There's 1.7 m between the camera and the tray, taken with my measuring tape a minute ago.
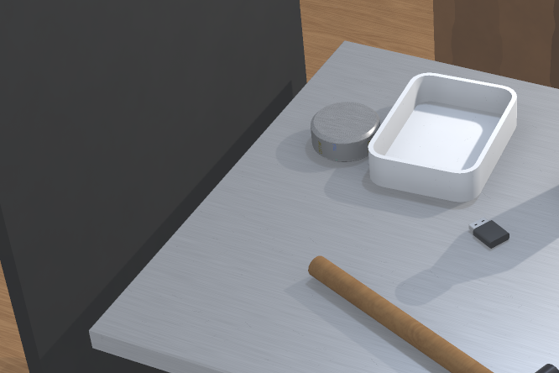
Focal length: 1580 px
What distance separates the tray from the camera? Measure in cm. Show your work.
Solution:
Distance from the camera = 170.0 cm (from the question)
So the depth is 170.0 cm.
